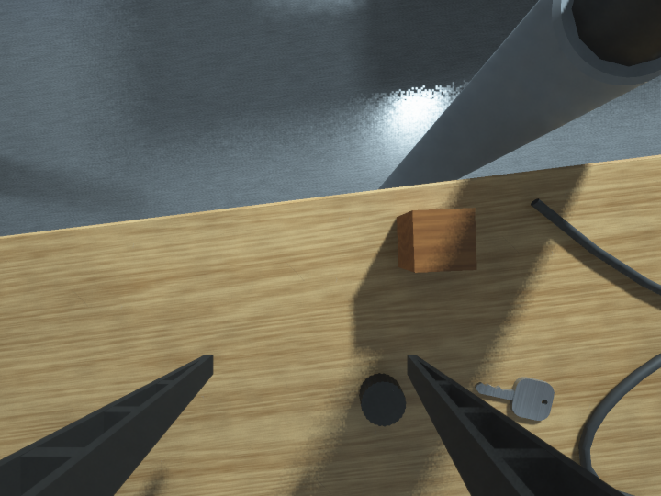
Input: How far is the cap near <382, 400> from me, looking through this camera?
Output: 17 centimetres
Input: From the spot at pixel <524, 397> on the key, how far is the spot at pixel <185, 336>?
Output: 23.7 centimetres
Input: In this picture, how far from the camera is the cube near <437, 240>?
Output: 14.5 centimetres
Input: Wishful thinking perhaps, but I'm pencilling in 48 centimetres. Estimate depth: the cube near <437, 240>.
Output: 14.5 centimetres
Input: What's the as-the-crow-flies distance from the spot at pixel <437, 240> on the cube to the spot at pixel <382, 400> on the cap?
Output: 11 centimetres
